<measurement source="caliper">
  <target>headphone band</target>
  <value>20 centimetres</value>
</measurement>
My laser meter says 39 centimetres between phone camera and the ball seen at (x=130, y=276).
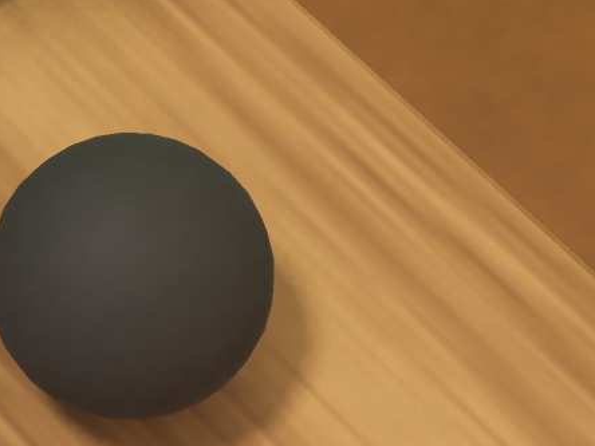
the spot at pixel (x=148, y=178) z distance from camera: 39.7 centimetres.
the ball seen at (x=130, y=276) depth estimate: 39 centimetres.
